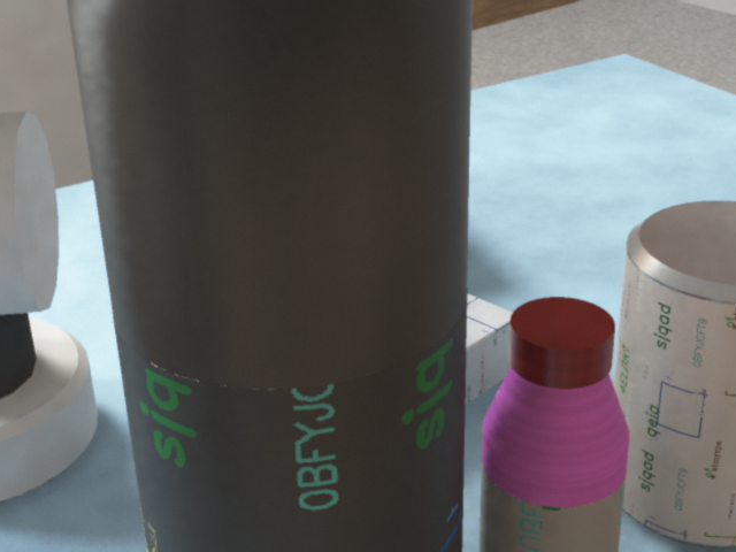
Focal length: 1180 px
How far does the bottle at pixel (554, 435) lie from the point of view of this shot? 33.7 centimetres.
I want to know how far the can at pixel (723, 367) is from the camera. 39.3 centimetres.
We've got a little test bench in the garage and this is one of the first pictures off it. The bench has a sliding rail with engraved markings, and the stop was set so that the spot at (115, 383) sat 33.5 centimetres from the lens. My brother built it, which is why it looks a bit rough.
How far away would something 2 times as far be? 67 centimetres.
